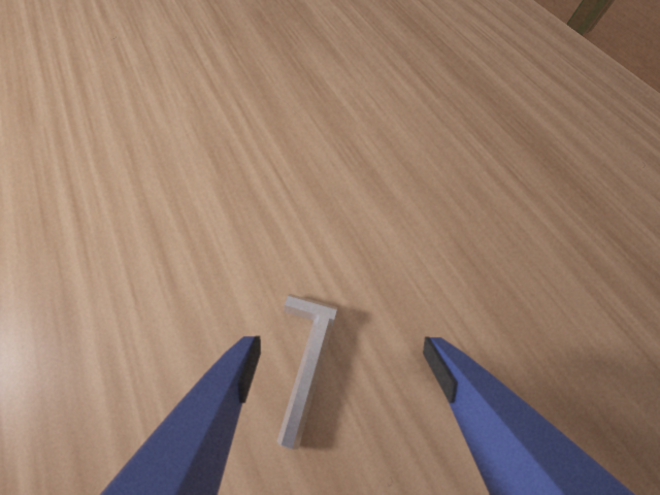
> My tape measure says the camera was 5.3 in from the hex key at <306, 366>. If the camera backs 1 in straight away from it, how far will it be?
6.3 in
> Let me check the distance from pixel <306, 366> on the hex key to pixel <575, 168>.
8.1 in
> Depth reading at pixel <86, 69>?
8.7 in
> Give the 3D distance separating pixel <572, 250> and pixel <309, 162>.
6.3 in
